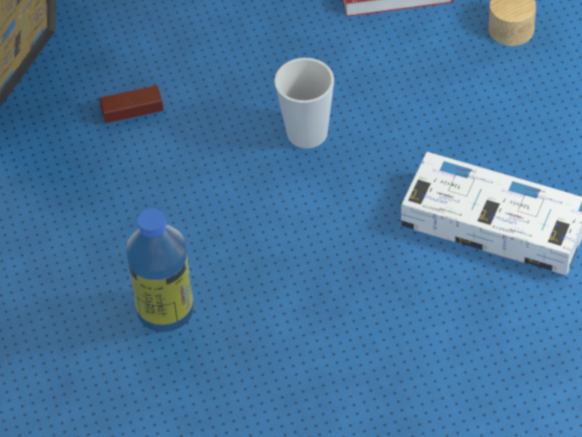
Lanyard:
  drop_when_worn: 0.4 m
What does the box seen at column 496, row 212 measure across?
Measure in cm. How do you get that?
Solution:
Depth ≈ 249.0 cm
Edge pixels: (484, 250), (506, 175)
Size in the image = sqrt((506 - 484)^2 + (250 - 175)^2) = 78 px
Focal length ≈ 2130 px
Physical size = depth * size in the image / focal length = 249.0 * 78 / 2130 = 9.1 cm
